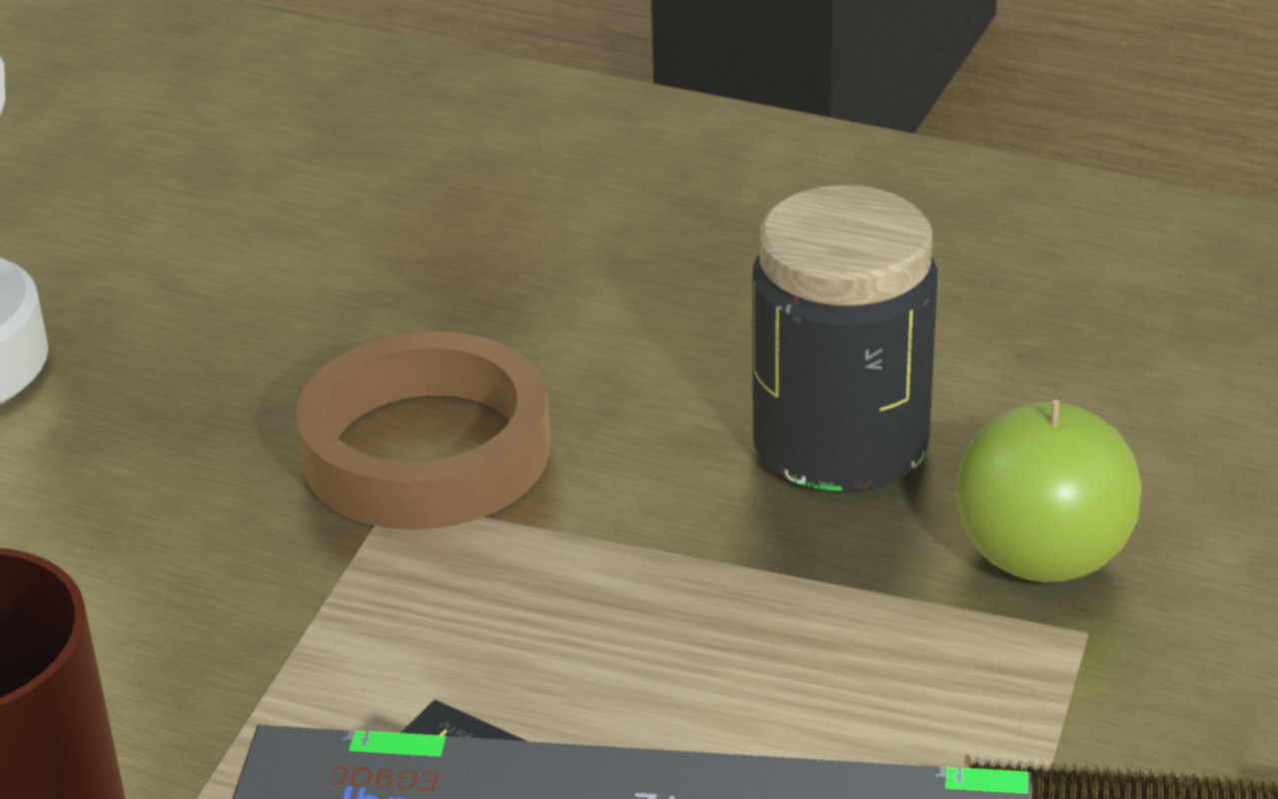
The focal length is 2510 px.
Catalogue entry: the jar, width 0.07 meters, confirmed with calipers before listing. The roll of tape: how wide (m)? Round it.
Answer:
0.1 meters
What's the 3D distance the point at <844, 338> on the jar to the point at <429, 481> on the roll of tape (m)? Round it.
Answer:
0.17 meters
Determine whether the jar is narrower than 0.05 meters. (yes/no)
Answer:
No
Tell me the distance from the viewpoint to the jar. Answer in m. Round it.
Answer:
0.95 meters
